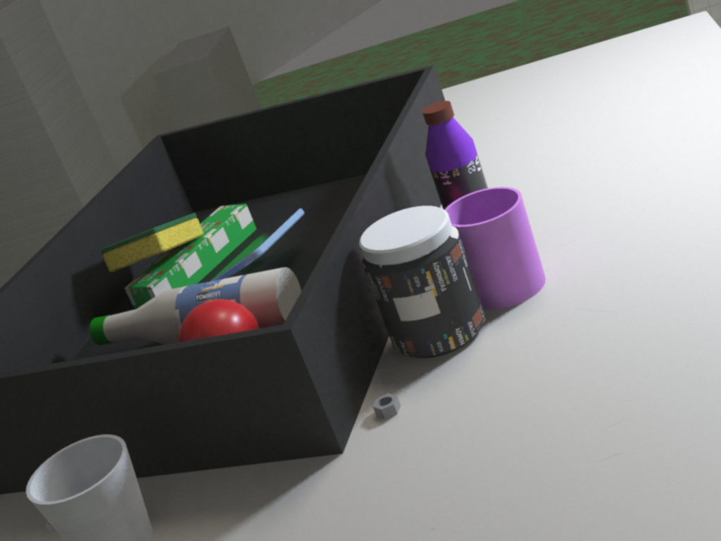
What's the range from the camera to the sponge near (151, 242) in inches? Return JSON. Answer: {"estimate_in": 46.4}
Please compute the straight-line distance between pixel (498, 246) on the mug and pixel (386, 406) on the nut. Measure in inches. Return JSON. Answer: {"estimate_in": 7.1}
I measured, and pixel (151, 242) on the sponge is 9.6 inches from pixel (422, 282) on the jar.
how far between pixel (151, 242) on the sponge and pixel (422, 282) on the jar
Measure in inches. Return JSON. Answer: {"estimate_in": 9.6}
